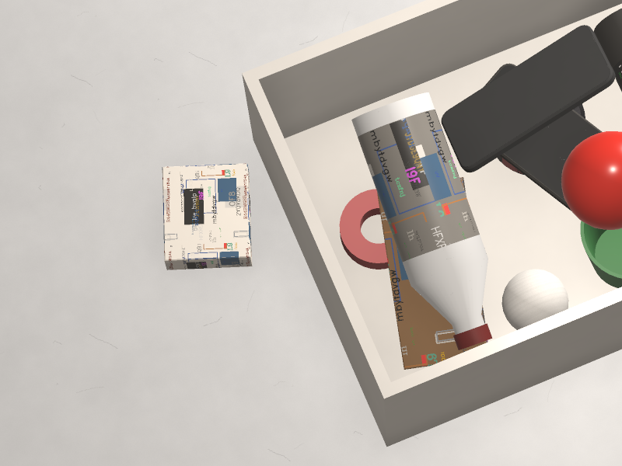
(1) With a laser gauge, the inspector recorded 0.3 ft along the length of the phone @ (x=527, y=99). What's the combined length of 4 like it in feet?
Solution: 1.2 ft
